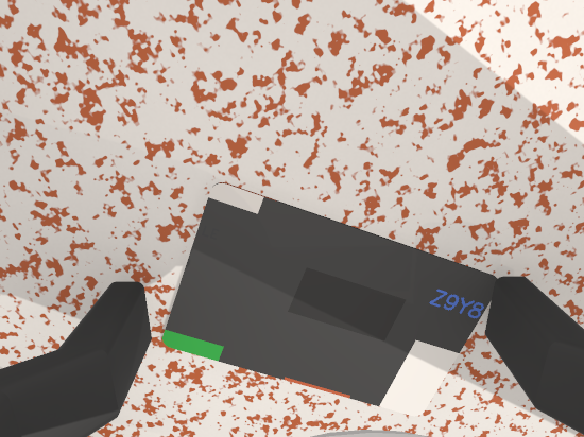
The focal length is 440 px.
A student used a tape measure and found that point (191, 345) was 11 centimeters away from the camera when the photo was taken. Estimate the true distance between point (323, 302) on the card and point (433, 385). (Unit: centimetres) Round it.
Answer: 4 centimeters
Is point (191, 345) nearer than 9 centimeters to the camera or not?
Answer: no
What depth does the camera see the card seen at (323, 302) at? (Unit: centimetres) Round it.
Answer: 11 centimeters
